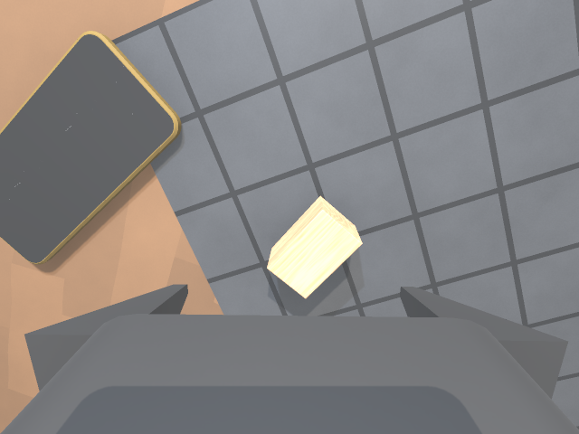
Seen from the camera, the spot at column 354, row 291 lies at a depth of 0.22 metres.
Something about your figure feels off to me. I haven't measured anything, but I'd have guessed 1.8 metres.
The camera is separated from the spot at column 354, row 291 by 0.22 metres.
